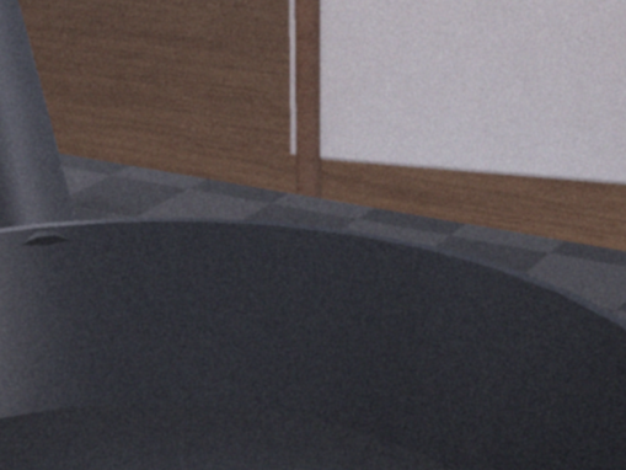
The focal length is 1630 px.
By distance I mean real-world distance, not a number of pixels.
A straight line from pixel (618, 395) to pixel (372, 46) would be 1408 mm long.
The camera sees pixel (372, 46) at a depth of 1739 mm.
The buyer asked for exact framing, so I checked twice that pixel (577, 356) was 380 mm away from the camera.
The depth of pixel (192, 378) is 432 mm.
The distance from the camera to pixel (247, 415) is 425 mm.
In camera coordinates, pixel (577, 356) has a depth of 380 mm.
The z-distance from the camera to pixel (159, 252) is 438 mm.
